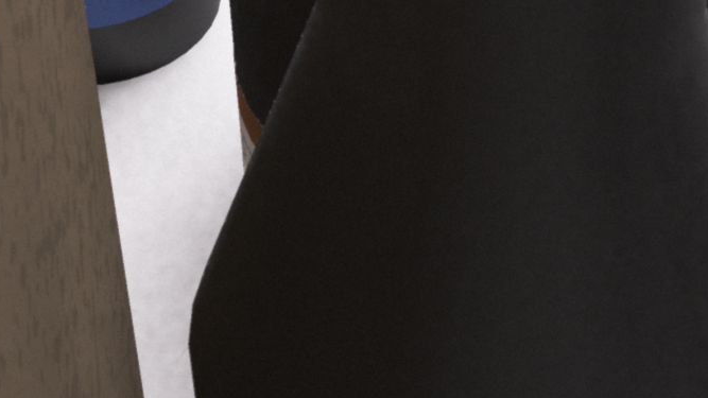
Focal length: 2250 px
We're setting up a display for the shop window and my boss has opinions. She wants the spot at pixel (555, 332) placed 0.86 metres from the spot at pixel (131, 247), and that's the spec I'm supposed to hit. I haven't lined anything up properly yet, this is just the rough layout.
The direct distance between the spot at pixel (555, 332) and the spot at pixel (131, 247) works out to 0.24 metres.
